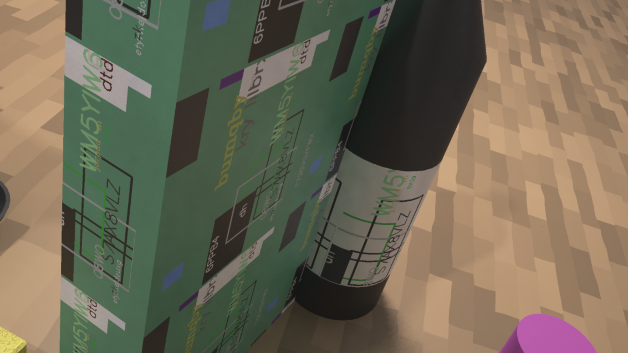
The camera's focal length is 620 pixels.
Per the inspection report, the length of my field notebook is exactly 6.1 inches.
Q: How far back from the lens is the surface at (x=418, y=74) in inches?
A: 14.7 inches
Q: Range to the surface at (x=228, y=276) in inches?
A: 13.7 inches
